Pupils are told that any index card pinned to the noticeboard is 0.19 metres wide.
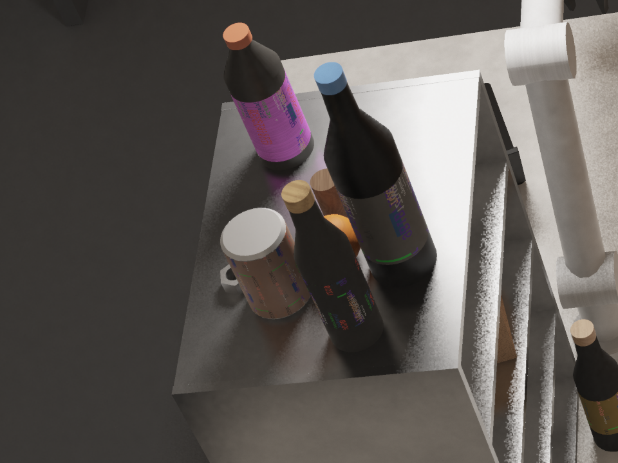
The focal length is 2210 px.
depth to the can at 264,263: 2.36 metres
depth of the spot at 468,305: 2.56 metres
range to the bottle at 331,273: 2.28 metres
